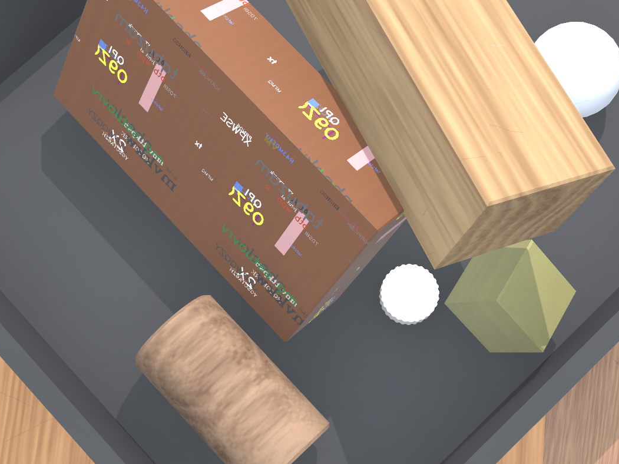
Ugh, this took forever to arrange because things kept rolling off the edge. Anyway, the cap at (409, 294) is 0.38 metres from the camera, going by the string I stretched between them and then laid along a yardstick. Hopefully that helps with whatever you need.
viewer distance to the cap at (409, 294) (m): 0.38
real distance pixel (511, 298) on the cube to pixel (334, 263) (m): 0.061
